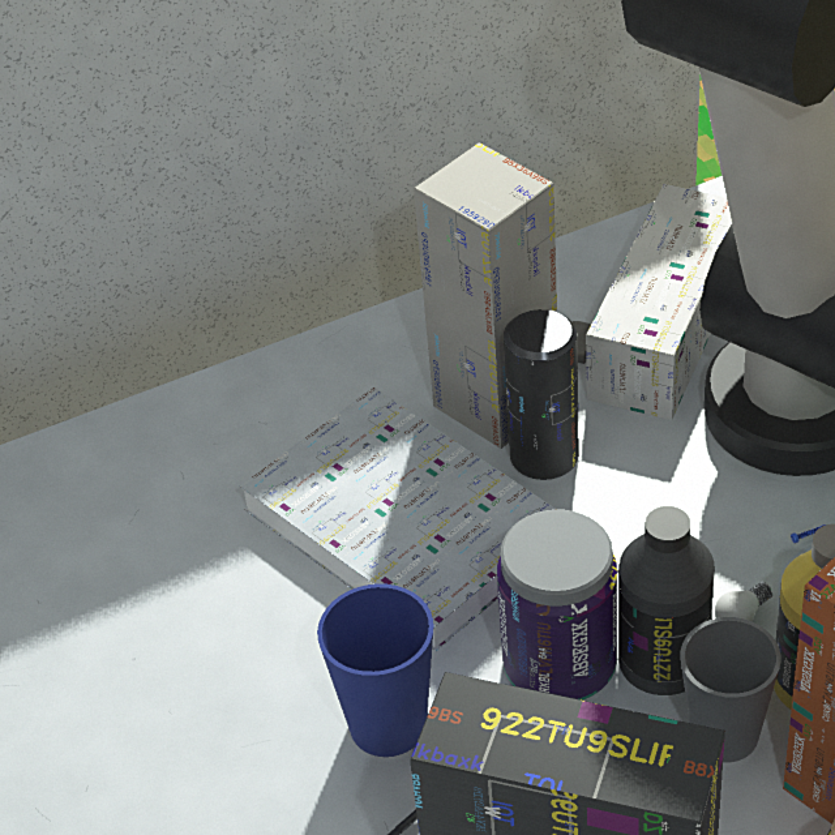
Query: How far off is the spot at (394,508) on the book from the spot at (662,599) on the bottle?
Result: They're about 0.25 m apart.
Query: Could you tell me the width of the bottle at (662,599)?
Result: 0.06 m, roughly.
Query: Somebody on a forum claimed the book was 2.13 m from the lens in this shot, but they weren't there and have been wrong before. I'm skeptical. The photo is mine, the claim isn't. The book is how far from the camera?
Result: Its depth is about 1.47 m.
